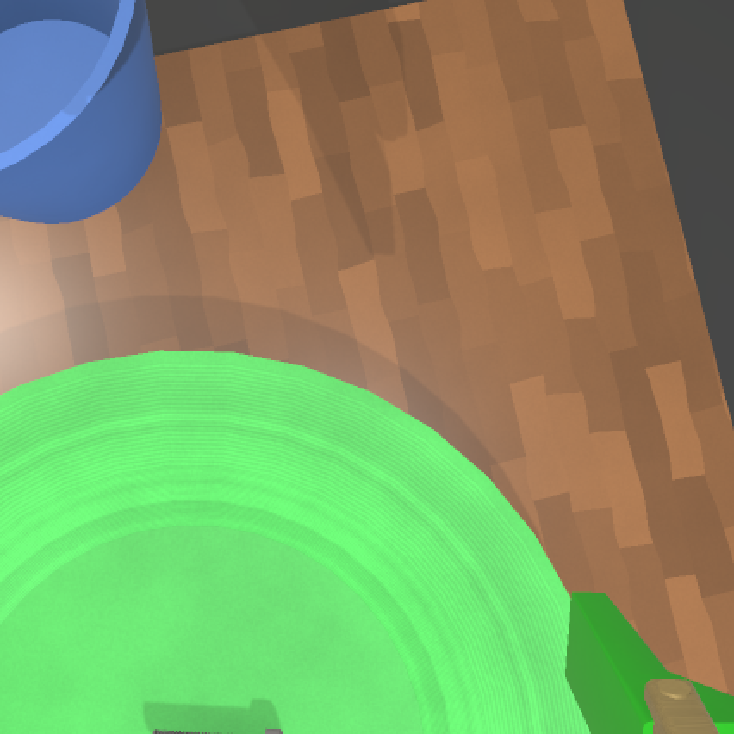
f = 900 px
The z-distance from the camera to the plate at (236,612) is 246 mm.
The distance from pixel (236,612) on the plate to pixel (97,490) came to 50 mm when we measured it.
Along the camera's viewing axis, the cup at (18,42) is 256 mm out.
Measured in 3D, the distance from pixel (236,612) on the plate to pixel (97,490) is 50 mm.
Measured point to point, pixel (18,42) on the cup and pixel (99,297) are 77 mm apart.
